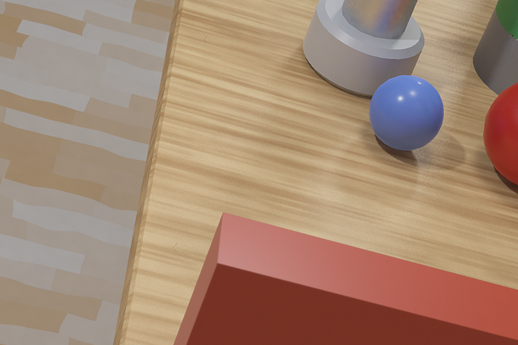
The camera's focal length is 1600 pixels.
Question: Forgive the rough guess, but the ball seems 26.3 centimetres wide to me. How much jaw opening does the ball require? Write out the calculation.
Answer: Distance from the camera: about 89.5 cm
Edges: (369, 108), (443, 117)
Size in the image = sqrt((443 - 369)^2 + (117 - 108)^2) = 75 px
Physical size = distance from the camera * size in the image / focal length = 89.5 * 75 / 1600 = 4.2 cm
